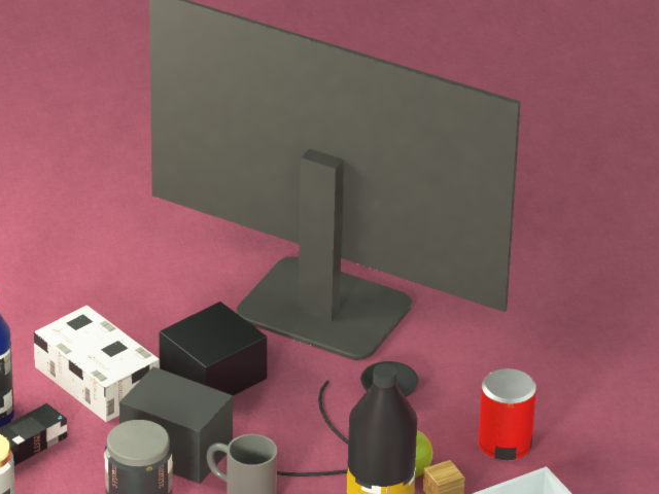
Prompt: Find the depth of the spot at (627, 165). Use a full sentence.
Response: The spot at (627, 165) is at a depth of 5.21 m.

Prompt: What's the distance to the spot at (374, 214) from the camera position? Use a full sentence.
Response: The camera sees the spot at (374, 214) at a depth of 4.75 m.

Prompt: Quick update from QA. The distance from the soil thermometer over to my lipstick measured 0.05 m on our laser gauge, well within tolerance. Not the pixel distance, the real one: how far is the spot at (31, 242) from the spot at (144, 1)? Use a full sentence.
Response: Taking depth into account, the spot at (31, 242) and the spot at (144, 1) are 0.68 m apart.

